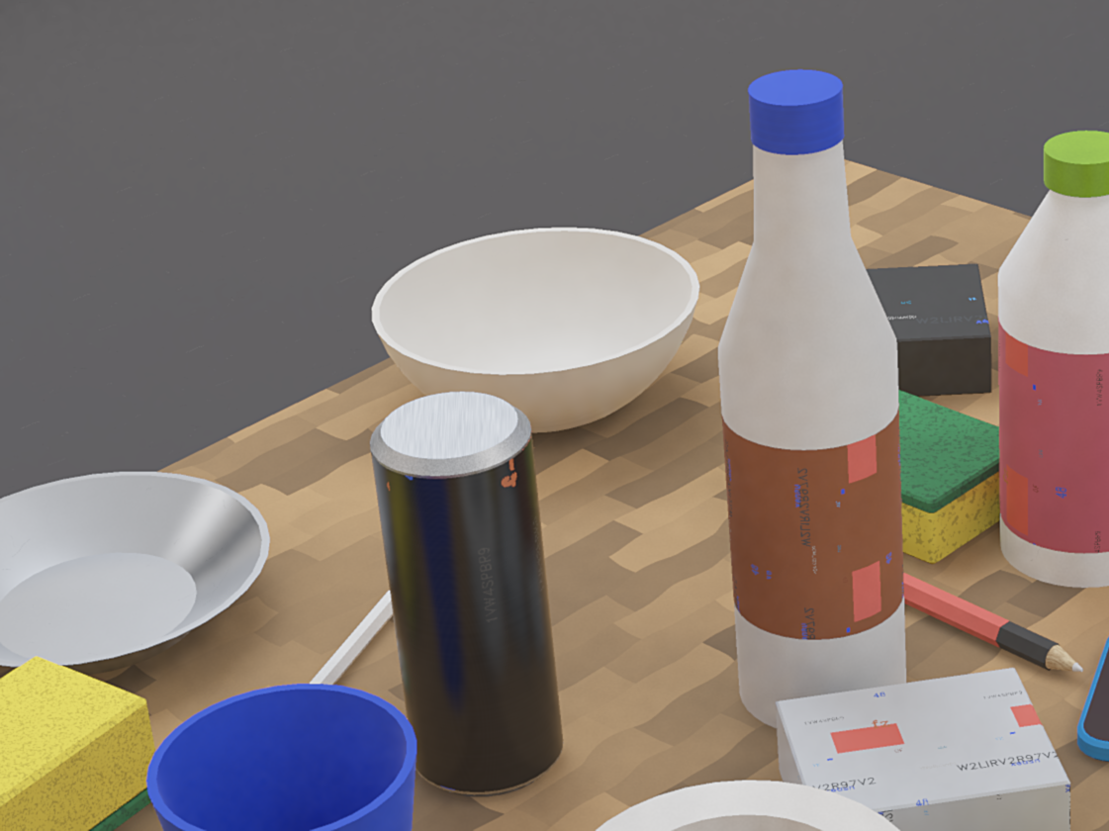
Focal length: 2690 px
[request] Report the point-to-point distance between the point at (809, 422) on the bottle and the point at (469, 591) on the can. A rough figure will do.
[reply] The distance is about 0.12 meters.
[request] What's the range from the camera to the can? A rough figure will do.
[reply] Around 0.88 meters.
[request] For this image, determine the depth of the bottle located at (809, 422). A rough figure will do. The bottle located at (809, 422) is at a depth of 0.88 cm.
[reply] It looks closer to 0.88 meters, so I'd double-check that 0.88 cm.
